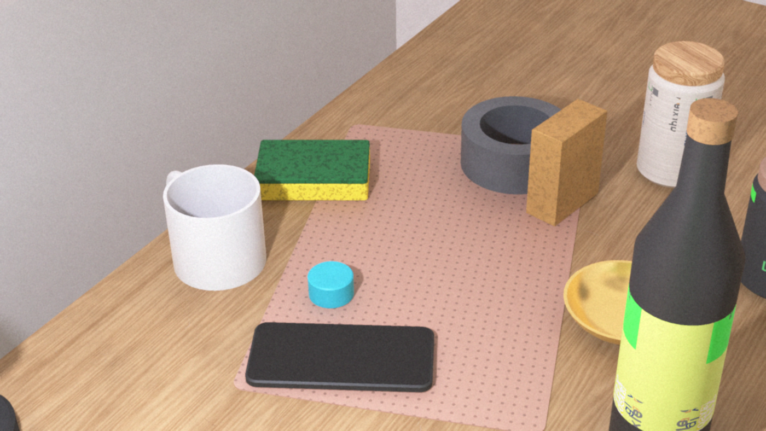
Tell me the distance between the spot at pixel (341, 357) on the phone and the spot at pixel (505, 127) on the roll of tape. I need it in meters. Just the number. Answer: 0.378
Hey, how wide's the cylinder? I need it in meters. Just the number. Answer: 0.04
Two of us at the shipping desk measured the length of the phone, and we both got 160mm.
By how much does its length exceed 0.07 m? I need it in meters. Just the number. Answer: 0.09
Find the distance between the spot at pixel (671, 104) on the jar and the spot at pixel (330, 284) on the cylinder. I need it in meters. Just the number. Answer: 0.39
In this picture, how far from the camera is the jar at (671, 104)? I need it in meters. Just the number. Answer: 1.201
